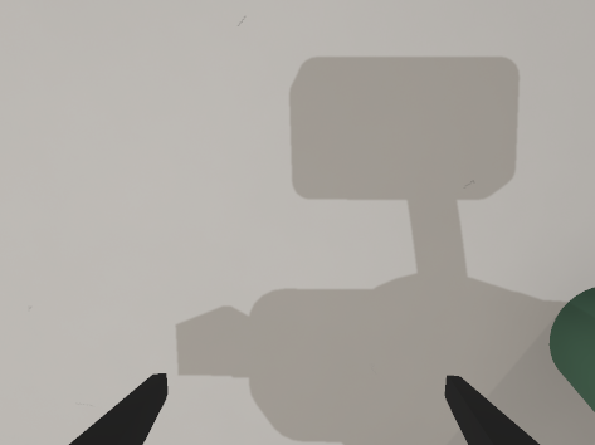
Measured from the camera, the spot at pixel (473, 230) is 18.9 cm away.
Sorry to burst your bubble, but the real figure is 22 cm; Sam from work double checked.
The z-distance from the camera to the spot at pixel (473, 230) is 22 cm.
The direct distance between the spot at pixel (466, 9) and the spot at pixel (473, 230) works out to 10.8 cm.
